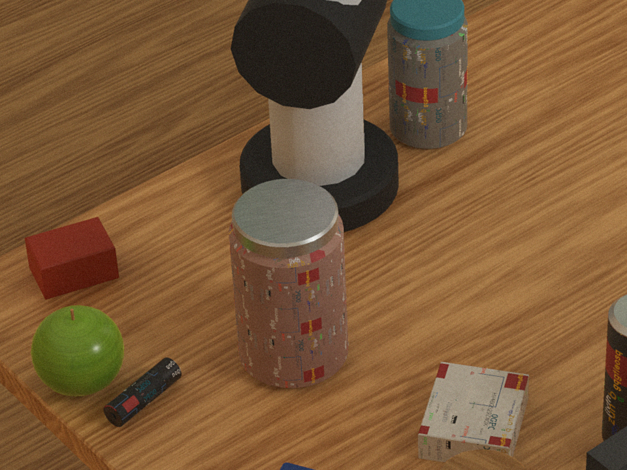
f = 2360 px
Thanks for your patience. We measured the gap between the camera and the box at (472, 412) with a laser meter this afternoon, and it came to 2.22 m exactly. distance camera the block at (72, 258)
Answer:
Depth: 2.4 m.
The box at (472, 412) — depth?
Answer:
2.22 m from the camera.
